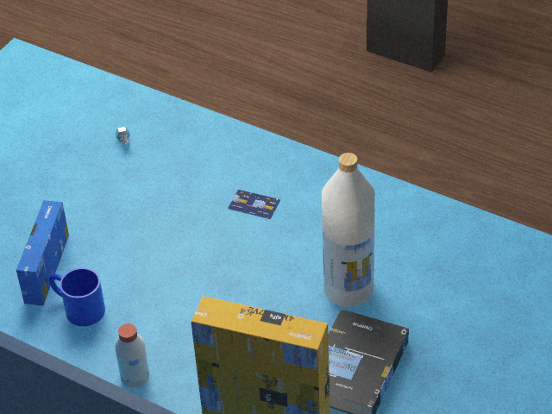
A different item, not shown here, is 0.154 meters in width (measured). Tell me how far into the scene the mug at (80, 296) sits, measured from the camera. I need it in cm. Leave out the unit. 261
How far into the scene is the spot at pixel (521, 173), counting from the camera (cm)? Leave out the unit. 370
